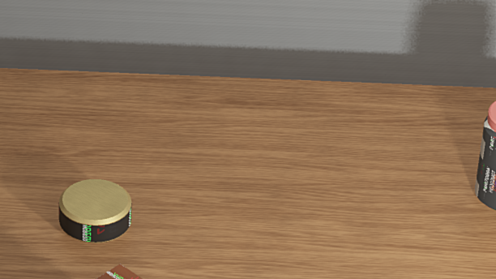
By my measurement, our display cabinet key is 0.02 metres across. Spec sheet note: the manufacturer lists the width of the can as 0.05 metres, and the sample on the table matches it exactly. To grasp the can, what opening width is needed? 0.05 metres
